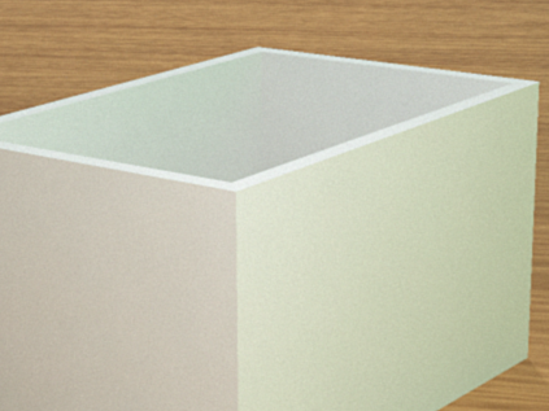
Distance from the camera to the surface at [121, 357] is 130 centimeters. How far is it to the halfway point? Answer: 65 centimeters
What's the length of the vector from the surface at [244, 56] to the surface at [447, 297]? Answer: 32 centimeters
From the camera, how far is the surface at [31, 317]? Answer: 134 centimeters
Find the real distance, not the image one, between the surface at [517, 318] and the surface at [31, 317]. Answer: 44 centimeters
